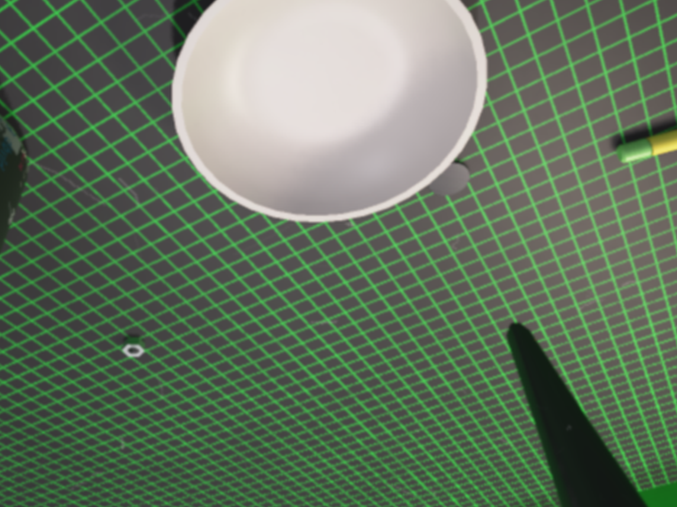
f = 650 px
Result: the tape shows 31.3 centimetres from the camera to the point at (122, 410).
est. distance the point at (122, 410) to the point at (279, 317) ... 10.2 centimetres
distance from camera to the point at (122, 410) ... 31.3 centimetres
